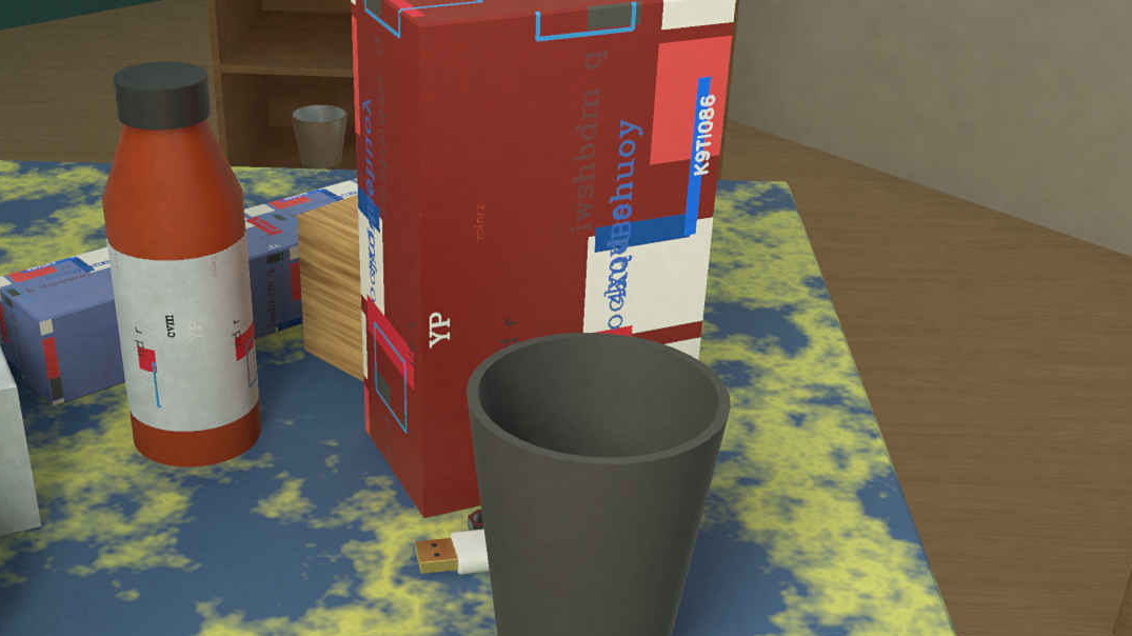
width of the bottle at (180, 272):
4.5 cm
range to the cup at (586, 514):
36.4 cm
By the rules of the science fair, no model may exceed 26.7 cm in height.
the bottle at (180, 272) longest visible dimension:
14 cm
